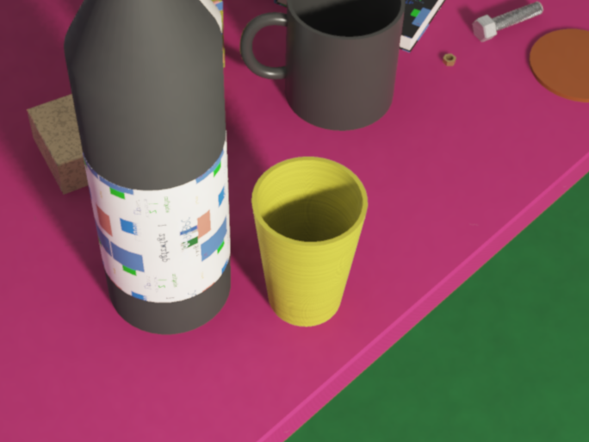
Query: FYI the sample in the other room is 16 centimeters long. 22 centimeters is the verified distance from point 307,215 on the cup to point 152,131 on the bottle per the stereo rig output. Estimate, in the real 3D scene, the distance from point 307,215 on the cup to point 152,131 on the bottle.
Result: 22 centimeters.
